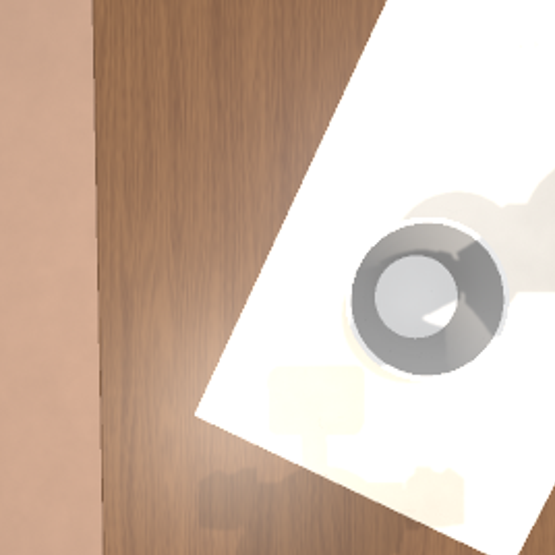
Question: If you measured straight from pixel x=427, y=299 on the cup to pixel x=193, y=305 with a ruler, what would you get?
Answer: 16.1 cm

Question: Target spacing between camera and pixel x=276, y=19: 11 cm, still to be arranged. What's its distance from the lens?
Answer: 42.7 cm

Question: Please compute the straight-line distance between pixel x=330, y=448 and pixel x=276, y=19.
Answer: 29.2 cm

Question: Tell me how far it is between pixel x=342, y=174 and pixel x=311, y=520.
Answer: 24.1 cm

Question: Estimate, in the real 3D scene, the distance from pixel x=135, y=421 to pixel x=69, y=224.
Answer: 83.7 cm

